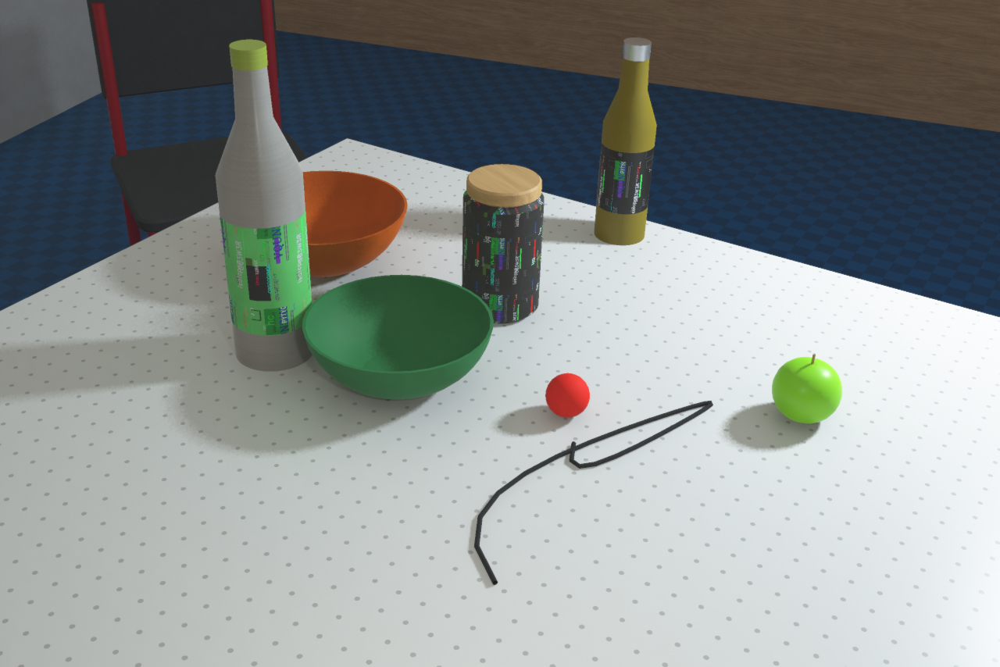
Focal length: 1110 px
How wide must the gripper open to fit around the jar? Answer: about 0.077 m
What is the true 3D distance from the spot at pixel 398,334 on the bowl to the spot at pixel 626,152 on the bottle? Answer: about 0.345 m
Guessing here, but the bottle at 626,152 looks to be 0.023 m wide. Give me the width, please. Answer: about 0.059 m
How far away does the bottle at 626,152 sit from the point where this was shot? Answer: about 1.237 m
